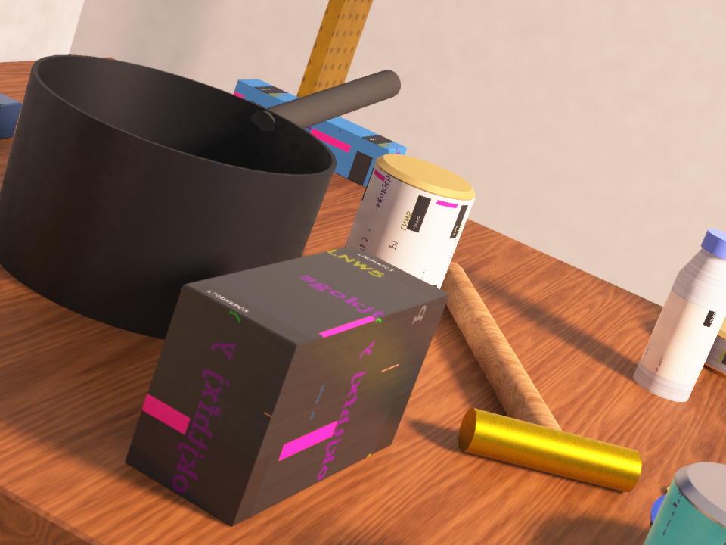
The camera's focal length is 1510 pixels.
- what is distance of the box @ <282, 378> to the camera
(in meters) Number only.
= 0.693
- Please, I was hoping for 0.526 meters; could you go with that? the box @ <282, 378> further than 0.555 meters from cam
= Yep
